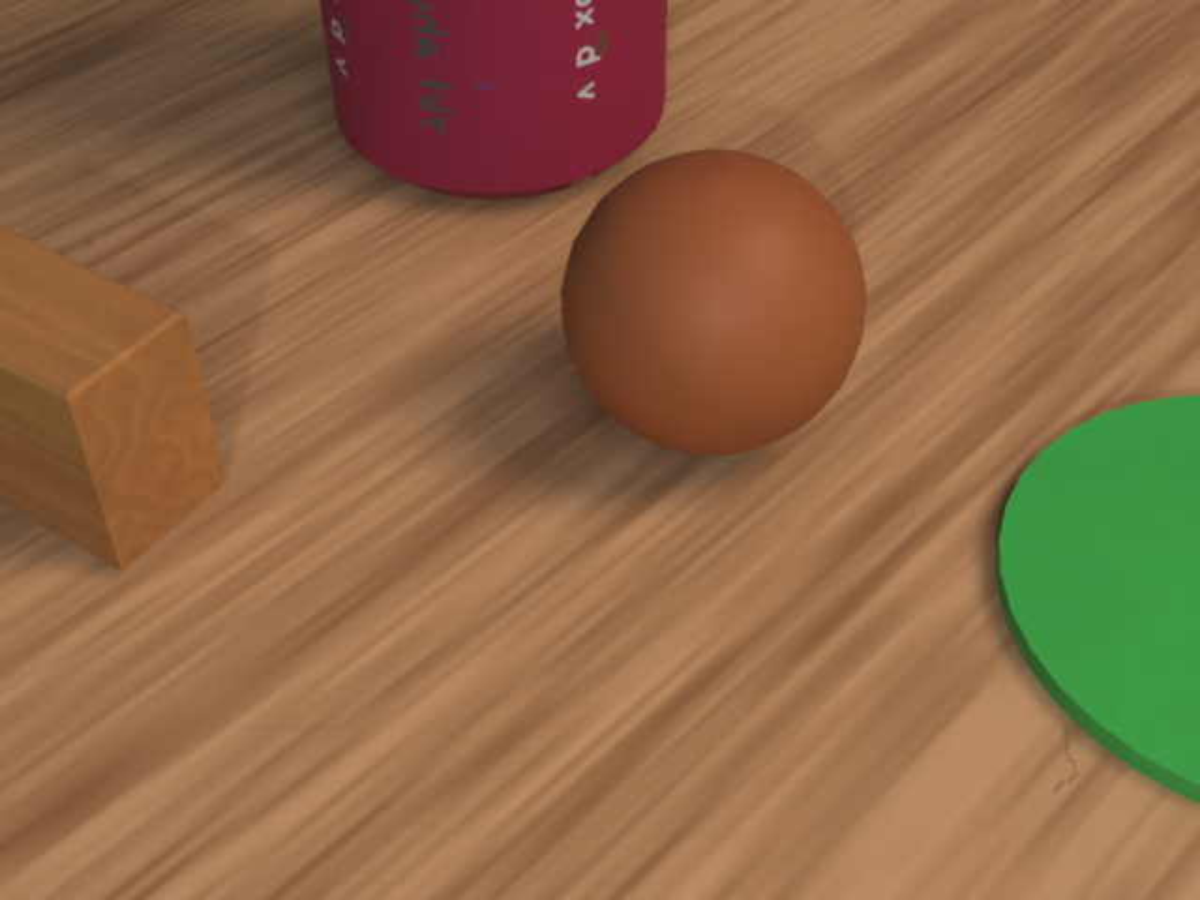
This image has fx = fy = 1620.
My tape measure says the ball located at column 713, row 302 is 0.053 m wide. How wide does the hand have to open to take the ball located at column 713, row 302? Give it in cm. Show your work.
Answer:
Physical span ≈ 5.3 cm (your figure)
So the width is 5.3 cm.
